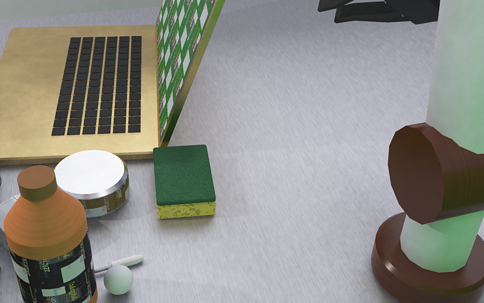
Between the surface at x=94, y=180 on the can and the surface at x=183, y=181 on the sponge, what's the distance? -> Around 9.8 centimeters.
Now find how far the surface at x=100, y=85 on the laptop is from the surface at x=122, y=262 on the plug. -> The distance is about 33.8 centimeters.
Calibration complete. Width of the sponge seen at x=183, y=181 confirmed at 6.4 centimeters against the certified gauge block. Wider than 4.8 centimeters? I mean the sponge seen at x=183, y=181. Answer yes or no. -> yes
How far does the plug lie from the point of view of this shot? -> The camera is 63.2 centimeters from the plug.
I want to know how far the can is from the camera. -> Depth: 68.9 centimeters.
